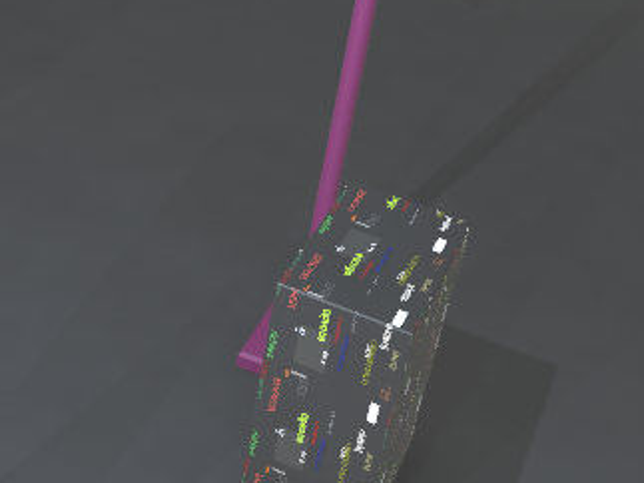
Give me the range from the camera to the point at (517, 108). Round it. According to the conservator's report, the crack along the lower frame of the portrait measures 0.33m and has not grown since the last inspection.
1.06m.
